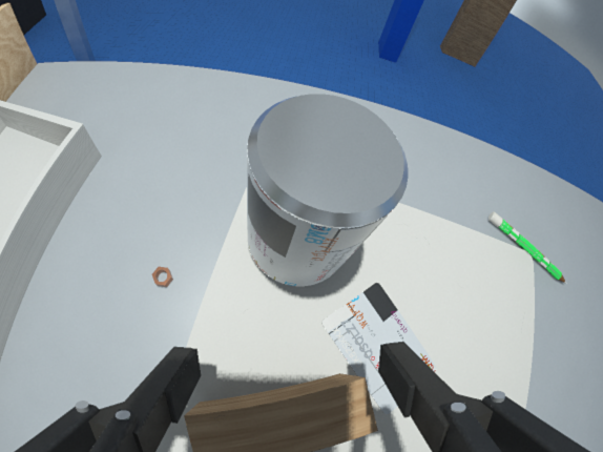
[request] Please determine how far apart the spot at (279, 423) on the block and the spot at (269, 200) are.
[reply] roughly 4.3in
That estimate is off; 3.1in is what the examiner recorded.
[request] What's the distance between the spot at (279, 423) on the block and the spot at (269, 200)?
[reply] 3.1in
